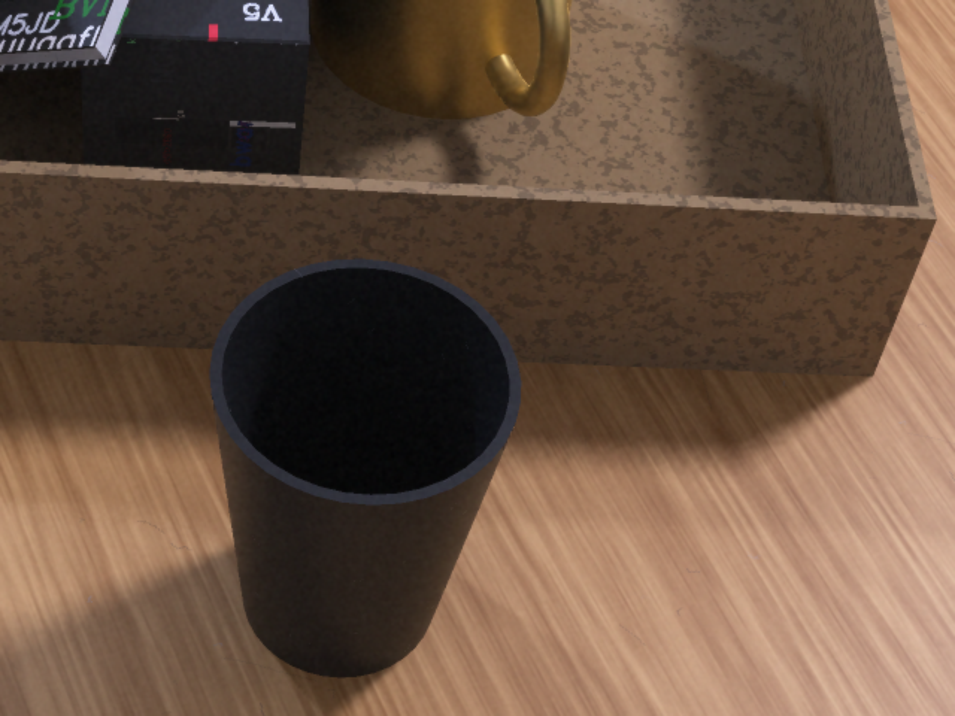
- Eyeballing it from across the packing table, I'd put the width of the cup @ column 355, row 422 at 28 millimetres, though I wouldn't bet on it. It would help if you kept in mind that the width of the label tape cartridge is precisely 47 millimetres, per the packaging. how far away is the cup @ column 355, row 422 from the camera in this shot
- 636 millimetres
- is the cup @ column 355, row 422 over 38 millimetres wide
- yes
